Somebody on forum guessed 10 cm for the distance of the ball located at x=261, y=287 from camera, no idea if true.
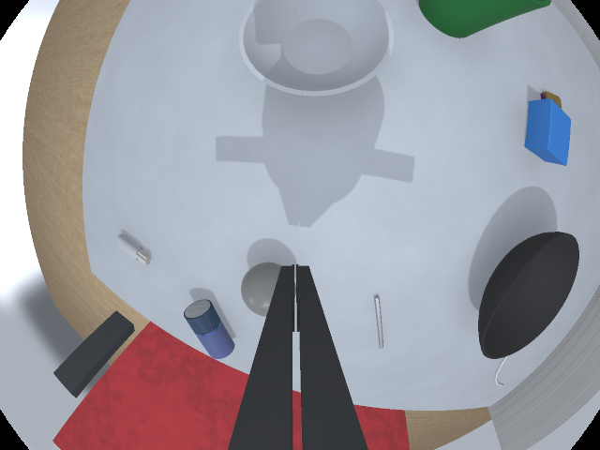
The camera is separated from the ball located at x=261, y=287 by 14 cm.
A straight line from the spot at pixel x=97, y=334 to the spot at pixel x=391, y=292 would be 234 cm long.
